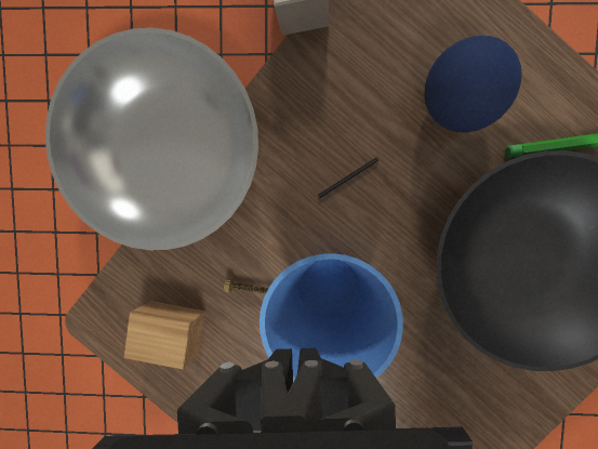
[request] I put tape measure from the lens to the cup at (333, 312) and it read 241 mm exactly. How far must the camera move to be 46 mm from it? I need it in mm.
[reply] 195 mm.
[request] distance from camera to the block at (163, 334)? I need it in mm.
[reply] 229 mm.
